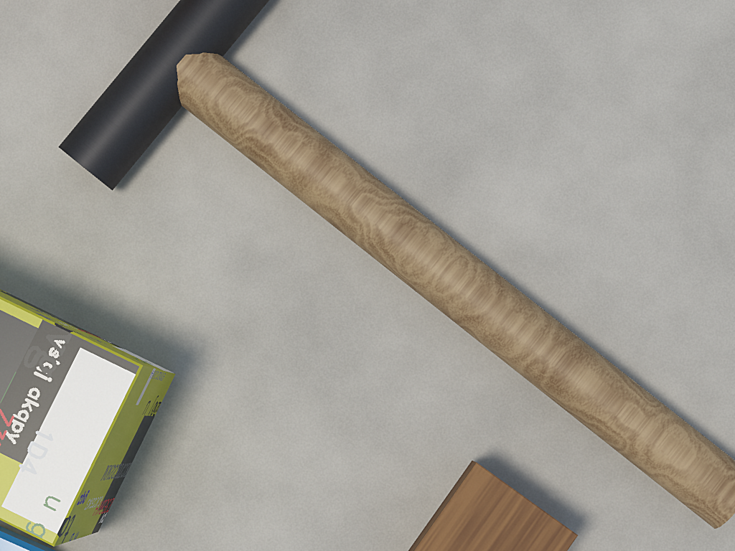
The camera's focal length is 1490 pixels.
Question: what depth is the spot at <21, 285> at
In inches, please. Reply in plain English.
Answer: Looks like 23.1in.

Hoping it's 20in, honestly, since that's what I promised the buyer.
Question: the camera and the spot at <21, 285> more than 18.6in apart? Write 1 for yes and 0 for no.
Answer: 1

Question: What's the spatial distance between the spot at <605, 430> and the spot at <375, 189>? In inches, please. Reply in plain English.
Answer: Close to 4.9in.

